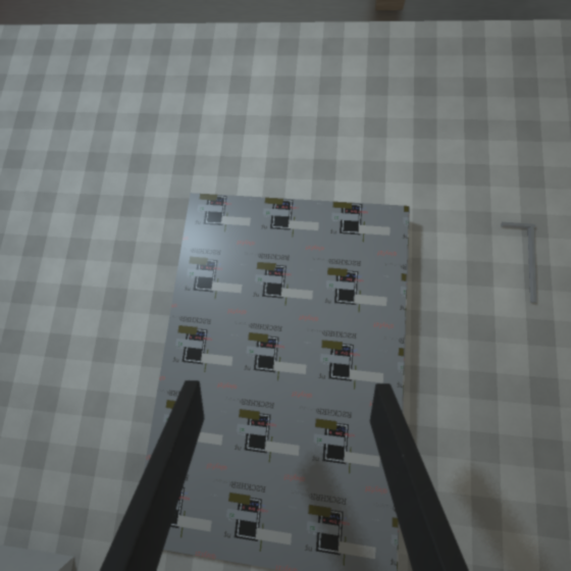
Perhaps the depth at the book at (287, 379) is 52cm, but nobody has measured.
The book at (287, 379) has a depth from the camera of 22cm.
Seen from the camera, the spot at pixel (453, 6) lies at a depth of 110cm.
